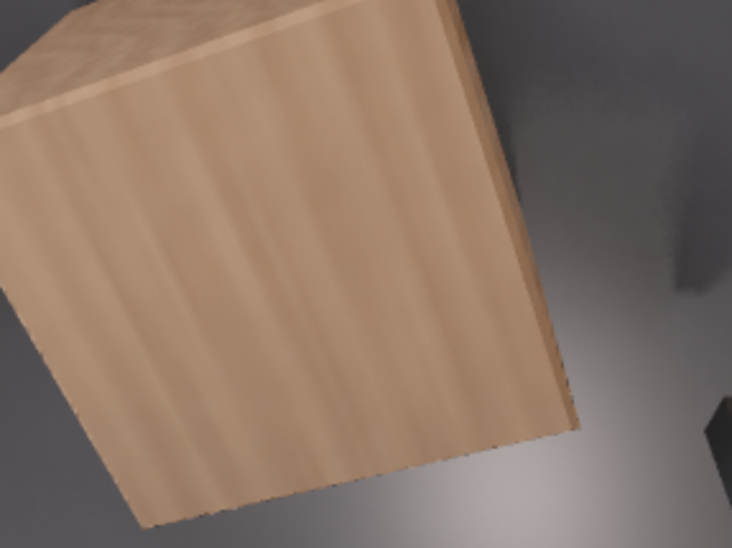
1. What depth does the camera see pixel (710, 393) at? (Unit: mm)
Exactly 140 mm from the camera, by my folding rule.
140 mm.
